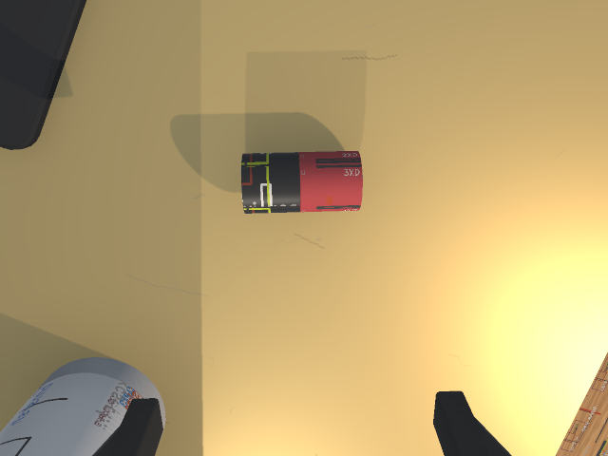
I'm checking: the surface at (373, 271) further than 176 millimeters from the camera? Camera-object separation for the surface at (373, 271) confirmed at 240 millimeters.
Yes.
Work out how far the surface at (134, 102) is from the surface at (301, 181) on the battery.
83 millimeters.
